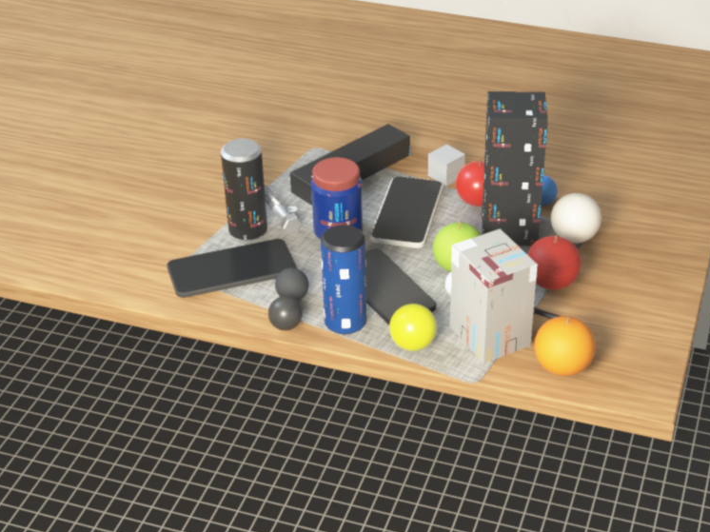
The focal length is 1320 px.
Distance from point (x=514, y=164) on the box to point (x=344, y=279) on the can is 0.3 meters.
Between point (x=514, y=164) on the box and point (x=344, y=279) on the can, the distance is 0.3 meters.
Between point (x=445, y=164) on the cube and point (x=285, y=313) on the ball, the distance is 0.4 meters.
